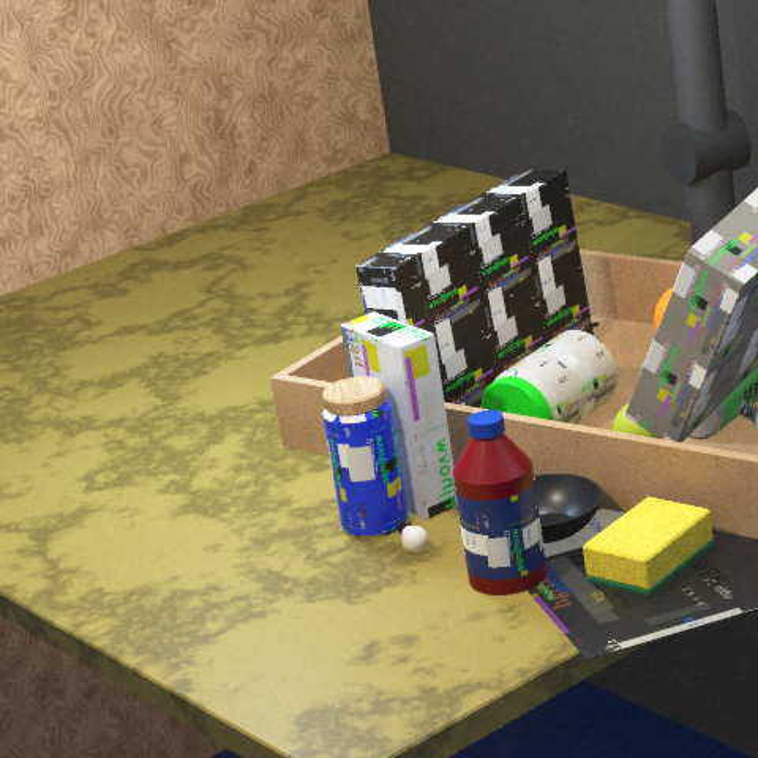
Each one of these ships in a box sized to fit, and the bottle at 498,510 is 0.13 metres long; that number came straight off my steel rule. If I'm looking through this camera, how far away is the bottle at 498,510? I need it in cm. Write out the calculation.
Actual span = 13.0 cm (given)
Edge pixels: (484, 410), (510, 593)
Apparent span = √((510 - 484)² + (593 - 410)²) = 185 px
Focal length ≈ 2300 px
Depth = focal length × actual span / apparent span = 2300 × 13.0 / 185 = 161.6 cm
